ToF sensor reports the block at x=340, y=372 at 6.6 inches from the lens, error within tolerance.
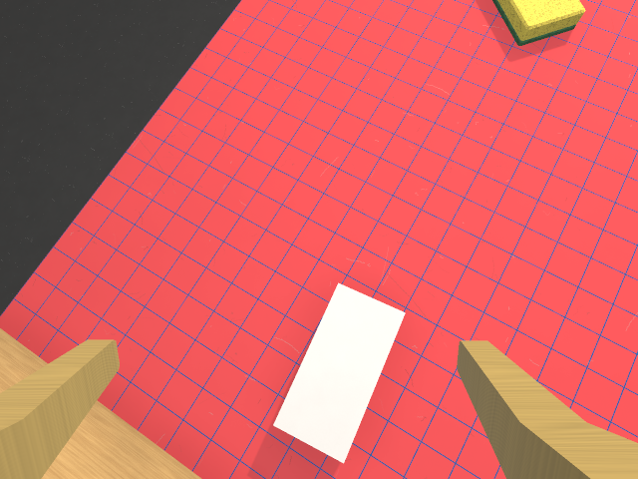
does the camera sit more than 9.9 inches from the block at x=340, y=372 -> no
